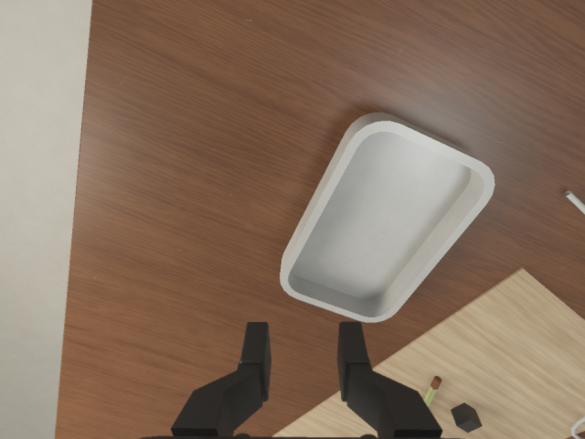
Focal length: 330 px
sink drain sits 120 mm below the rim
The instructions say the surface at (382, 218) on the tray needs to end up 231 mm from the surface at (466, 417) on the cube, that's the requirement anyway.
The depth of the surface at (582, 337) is 324 mm.
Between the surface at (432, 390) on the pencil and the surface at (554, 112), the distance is 298 mm.
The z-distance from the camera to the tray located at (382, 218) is 265 mm.
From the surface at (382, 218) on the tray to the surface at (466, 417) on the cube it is 279 mm.
